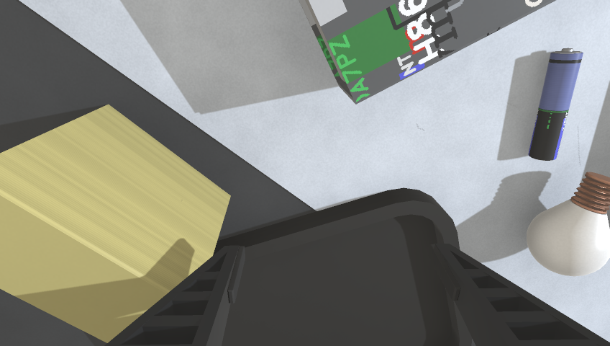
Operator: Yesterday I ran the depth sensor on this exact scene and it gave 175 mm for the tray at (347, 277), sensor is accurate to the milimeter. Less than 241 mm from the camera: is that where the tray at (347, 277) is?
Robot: Yes.
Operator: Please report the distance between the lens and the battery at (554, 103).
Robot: 138 mm.
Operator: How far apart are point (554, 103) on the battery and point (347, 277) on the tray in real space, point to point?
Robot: 119 mm.
